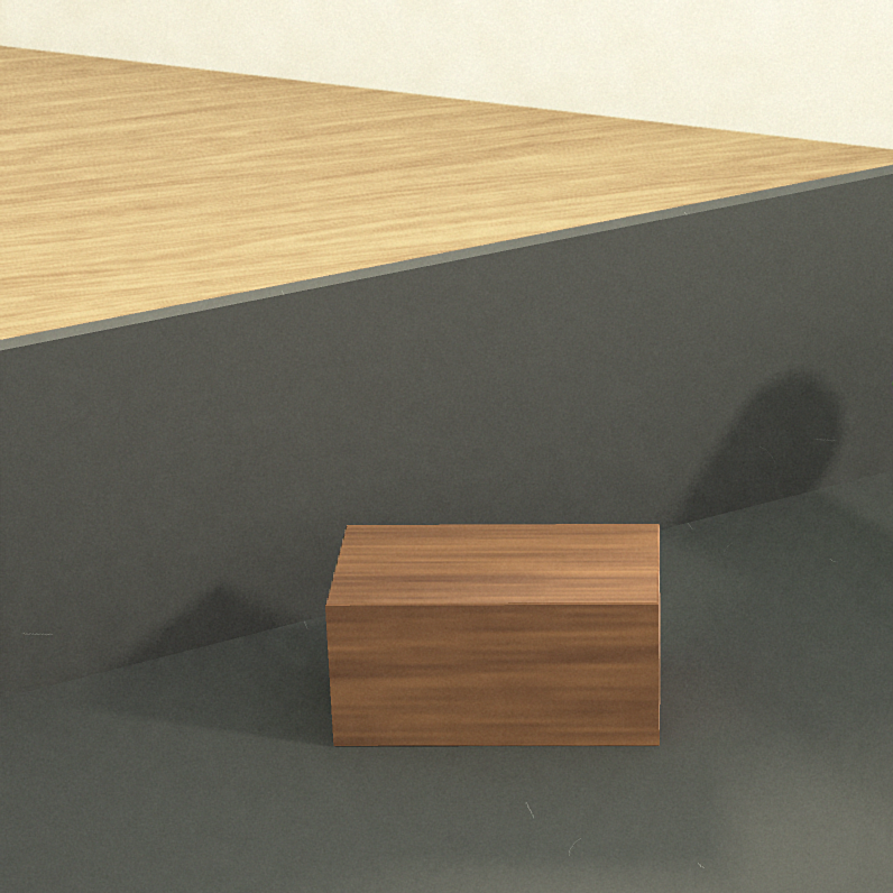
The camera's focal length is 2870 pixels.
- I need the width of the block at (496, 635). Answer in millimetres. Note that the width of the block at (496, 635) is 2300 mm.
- That 2300 mm doesn't fit this picture. I'd estimate 62 mm.
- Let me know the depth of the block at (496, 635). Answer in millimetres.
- 538 mm.
